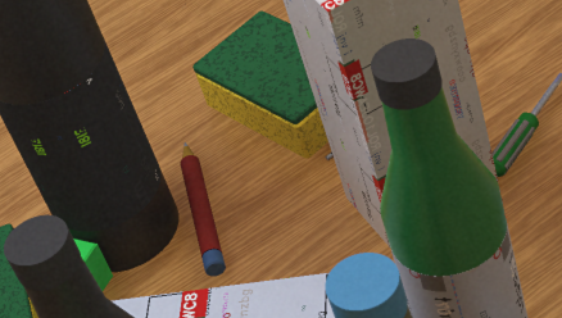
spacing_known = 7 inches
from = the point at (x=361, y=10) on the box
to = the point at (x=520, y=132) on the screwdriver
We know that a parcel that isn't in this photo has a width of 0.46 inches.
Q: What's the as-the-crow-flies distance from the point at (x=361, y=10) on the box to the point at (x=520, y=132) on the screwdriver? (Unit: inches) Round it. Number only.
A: 7
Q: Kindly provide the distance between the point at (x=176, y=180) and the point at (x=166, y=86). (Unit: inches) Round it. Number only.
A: 4
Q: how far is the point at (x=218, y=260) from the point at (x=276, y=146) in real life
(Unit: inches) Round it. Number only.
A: 4
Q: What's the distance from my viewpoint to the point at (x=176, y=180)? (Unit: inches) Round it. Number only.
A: 35
